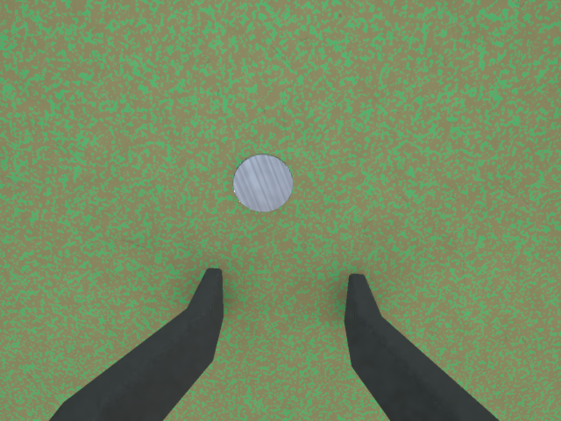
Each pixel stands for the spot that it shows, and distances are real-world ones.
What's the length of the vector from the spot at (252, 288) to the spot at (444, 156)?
3 inches.
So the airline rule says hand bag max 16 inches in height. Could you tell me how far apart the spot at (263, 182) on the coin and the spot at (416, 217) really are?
2 inches.
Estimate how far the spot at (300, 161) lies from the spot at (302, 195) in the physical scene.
0.4 inches.
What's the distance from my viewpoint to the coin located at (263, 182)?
5.3 inches.
